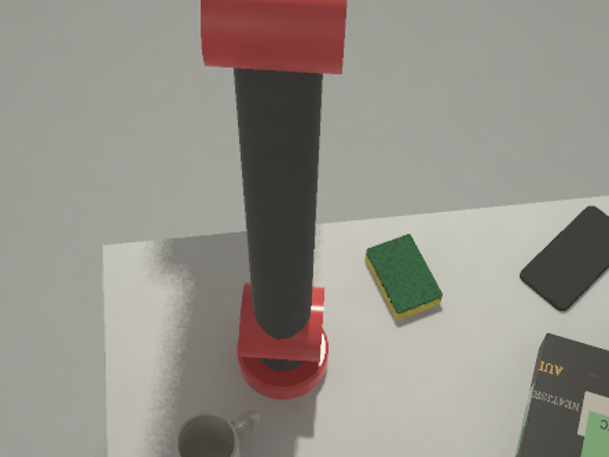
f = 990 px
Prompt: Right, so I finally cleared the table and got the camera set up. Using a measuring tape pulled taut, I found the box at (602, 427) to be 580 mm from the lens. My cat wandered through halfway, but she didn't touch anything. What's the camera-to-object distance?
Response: Depth: 580 mm.

